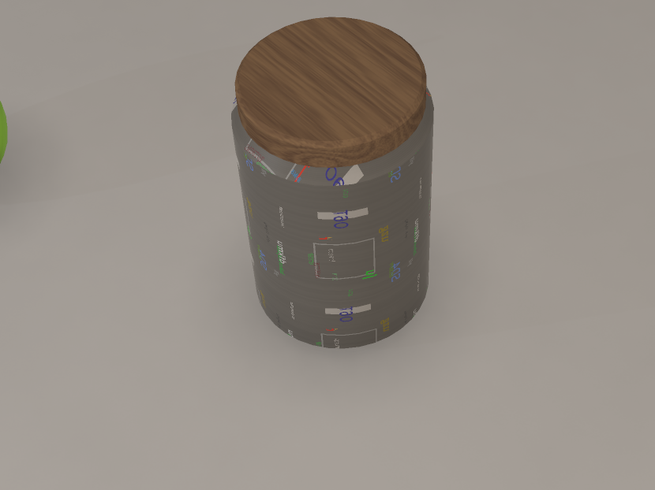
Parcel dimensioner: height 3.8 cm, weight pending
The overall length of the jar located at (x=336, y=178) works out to 15.5 cm.
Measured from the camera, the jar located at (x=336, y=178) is 46.8 cm away.
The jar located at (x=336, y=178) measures 8.1 cm across.
